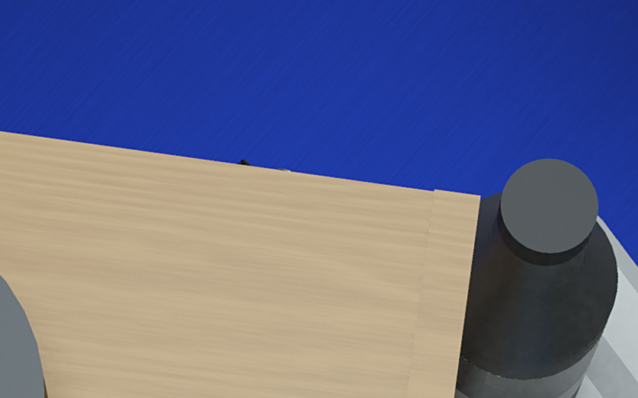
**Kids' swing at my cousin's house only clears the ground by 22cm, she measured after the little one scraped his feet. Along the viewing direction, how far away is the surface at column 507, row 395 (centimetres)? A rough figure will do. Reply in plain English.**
About 138cm from the camera.

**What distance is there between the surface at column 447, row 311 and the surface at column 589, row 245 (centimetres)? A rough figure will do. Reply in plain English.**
~17cm

